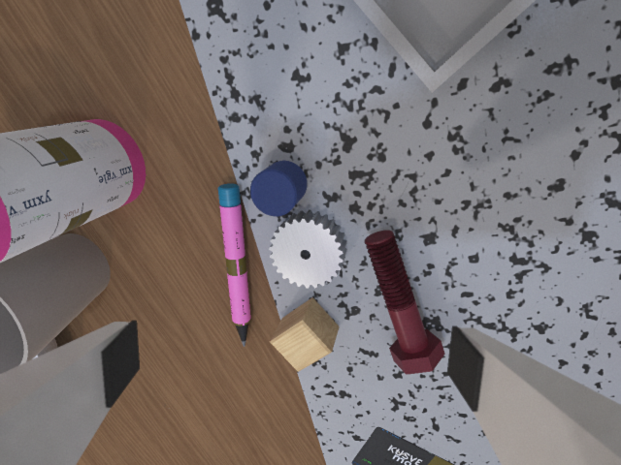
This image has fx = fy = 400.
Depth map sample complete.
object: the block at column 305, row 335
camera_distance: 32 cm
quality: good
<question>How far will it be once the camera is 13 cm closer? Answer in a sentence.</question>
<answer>That would be 19 cm.</answer>
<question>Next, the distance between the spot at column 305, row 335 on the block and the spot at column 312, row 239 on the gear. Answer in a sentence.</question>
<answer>It comes to 7.9 cm.</answer>
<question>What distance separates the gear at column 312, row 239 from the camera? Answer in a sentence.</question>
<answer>That's 30.7 cm.</answer>
